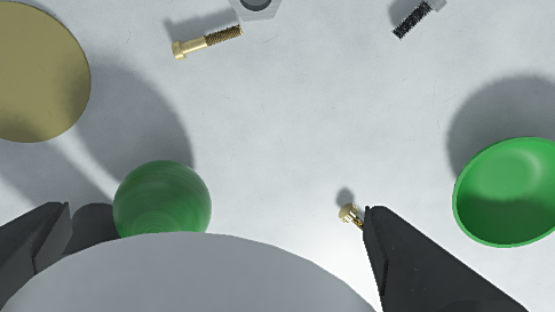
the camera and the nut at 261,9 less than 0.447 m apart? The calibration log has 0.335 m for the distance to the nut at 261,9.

yes

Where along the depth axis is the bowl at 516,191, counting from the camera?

approx. 0.411 m

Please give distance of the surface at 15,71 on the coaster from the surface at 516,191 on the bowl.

approx. 0.354 m

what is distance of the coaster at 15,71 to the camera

approx. 0.356 m

